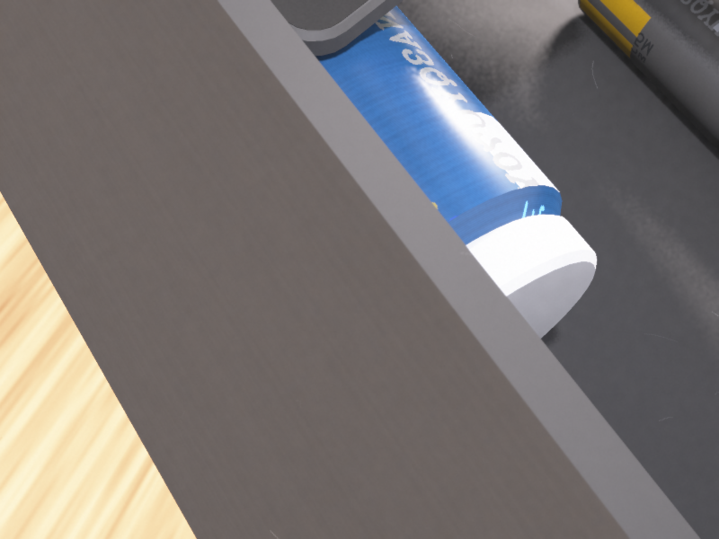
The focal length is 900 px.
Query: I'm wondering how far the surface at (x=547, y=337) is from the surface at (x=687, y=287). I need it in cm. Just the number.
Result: 7.8
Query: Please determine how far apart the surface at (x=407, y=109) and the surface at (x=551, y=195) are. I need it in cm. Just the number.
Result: 4.2
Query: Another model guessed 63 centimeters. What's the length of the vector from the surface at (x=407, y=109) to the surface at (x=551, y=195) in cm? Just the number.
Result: 4.2
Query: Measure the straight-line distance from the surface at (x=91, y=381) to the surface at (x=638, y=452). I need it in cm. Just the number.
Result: 16.7
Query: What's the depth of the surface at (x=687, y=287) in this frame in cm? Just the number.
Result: 34.2
